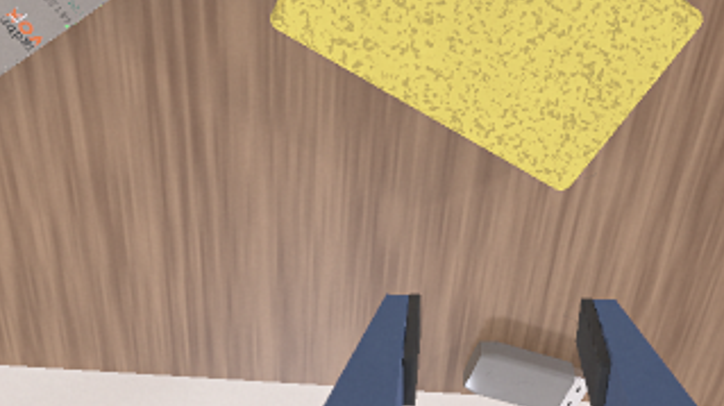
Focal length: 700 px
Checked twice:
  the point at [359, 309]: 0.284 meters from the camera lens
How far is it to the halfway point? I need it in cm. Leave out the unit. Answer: 14.2
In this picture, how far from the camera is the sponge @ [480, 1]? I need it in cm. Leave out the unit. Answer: 19.2
